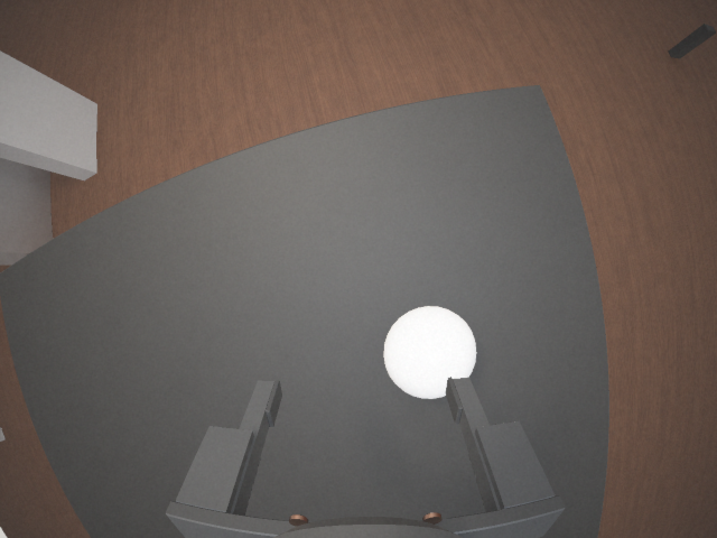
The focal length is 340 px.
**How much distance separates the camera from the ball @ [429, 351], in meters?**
0.202 meters.

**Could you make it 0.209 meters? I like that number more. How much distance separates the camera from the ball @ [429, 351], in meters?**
0.202 meters.

